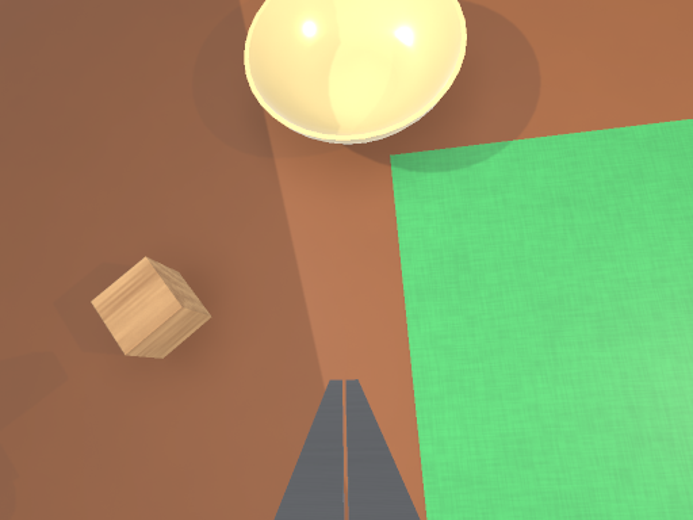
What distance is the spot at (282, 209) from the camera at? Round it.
Approx. 28 centimeters
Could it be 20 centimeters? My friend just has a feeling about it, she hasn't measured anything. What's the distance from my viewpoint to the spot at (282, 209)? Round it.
Approx. 28 centimeters
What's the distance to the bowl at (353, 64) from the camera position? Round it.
Approx. 30 centimeters
